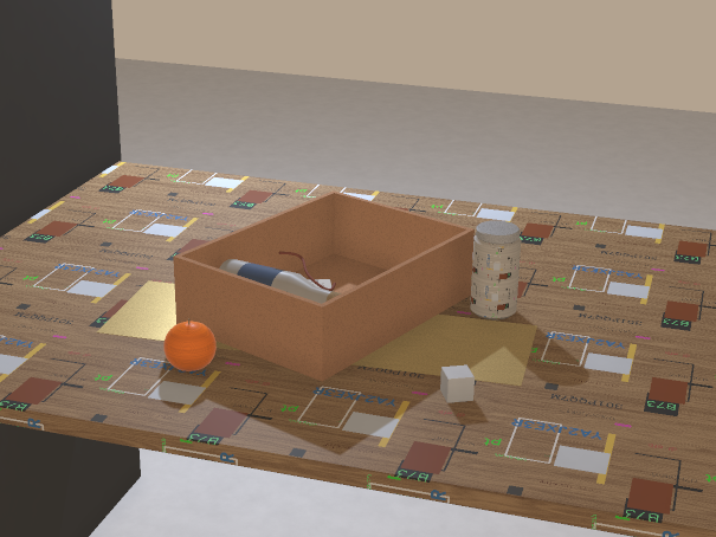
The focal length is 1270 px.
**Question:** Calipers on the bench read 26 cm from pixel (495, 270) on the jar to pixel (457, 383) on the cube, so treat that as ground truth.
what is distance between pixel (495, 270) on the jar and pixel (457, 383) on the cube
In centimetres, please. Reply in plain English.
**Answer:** The straight-line distance between pixel (495, 270) on the jar and pixel (457, 383) on the cube is 26 cm.

